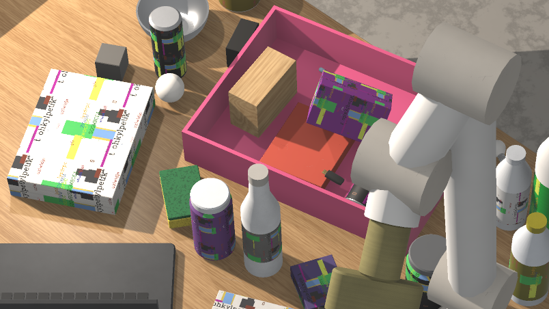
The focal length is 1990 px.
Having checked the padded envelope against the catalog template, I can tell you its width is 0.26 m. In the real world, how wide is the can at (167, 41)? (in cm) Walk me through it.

Distance from the camera ≈ 323.0 cm
Edges: (152, 44), (183, 41)
Size in pixels = √((183 - 152)² + (44 - 41)²) = 31 px
Physical size = distance from the camera × size in pixels / focal length = 323.0 × 31 / 1990 = 5.0 cm
